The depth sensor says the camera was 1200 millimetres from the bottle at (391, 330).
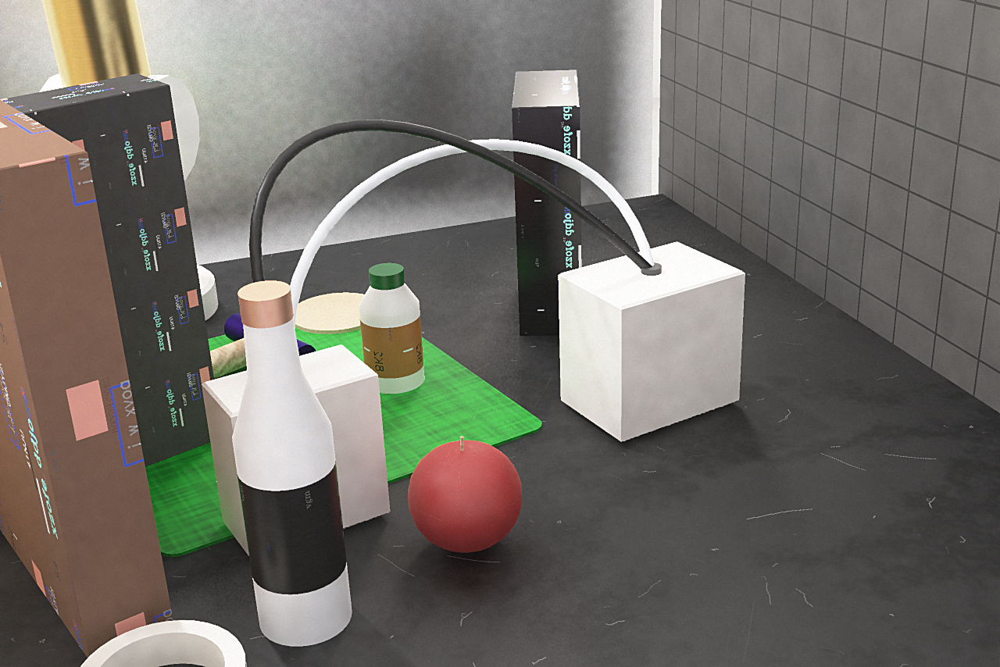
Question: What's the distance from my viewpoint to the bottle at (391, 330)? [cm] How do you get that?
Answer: Depth = 120.0 cm (your figure)
There's nothing to calculate: the depth is 120.0 cm.
